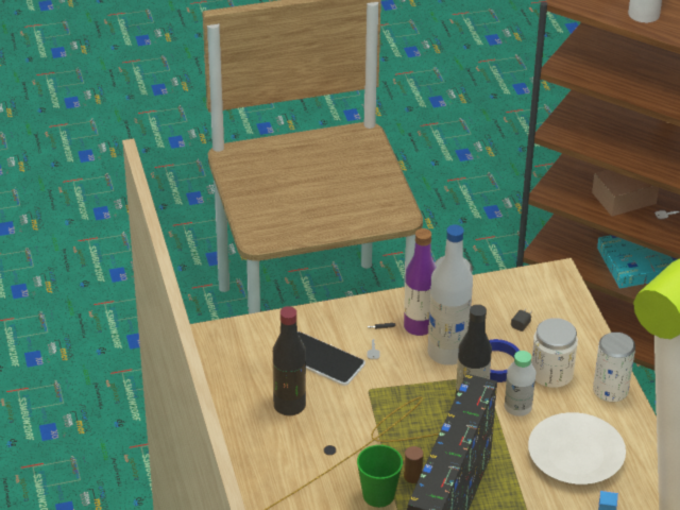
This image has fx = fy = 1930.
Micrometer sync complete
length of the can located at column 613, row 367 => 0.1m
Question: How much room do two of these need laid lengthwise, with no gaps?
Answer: 0.2m

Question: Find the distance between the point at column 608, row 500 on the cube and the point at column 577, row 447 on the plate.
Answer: 0.12m

